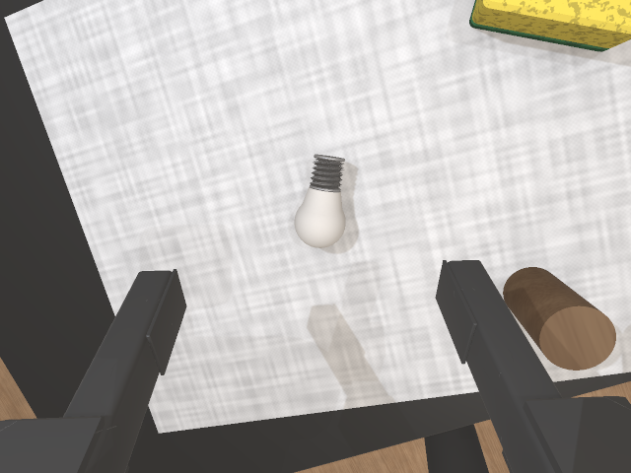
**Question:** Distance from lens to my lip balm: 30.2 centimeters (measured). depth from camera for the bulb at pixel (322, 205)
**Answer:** Around 20.1 centimeters

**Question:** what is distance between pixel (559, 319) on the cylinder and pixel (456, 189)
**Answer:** Around 8 centimeters

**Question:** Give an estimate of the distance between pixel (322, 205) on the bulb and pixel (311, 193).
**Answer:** Around 0.9 centimeters

